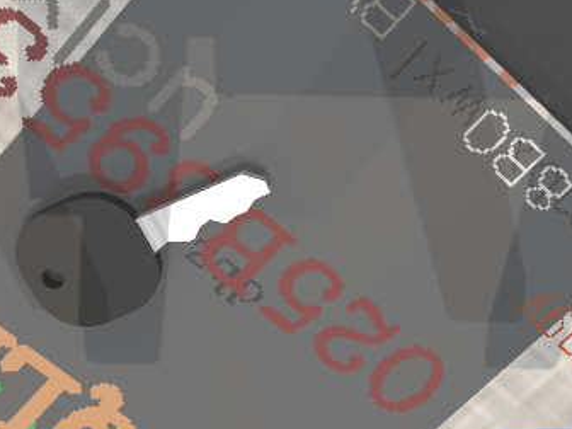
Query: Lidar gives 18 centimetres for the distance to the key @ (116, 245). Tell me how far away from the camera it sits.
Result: The camera is 18 centimetres from the key @ (116, 245).
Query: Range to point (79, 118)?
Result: 17.4 centimetres.
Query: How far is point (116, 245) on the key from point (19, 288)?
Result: It comes to 2.5 centimetres.
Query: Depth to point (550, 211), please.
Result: Depth: 17.6 centimetres.
